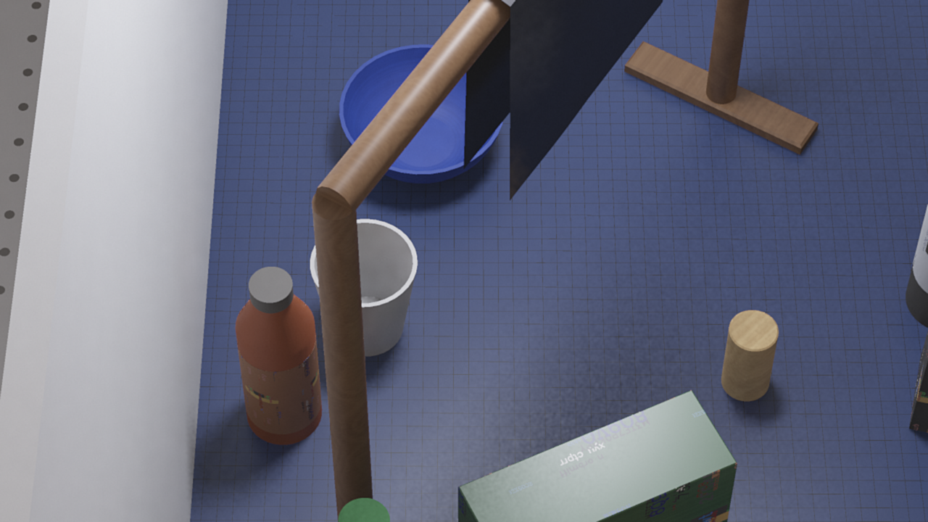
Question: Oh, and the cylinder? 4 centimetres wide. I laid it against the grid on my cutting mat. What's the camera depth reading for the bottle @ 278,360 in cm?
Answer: about 206 centimetres

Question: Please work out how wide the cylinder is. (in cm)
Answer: 4 centimetres

